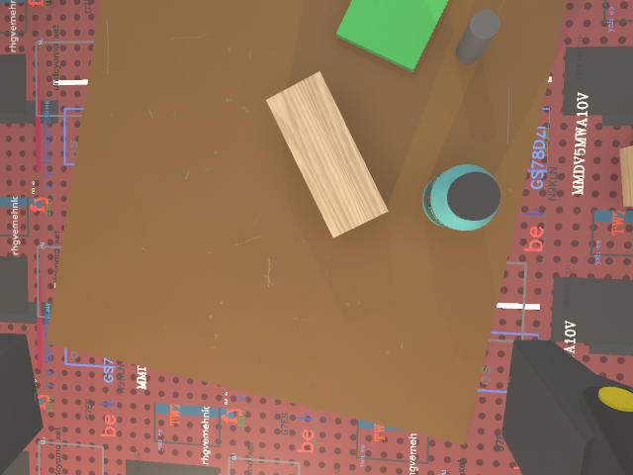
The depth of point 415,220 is 15.4 in.
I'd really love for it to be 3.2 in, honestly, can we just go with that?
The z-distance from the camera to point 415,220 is 15.4 in.
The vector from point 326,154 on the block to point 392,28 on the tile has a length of 5 in.
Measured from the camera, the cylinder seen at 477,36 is 12.8 in away.
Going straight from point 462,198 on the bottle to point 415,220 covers 3.8 in.
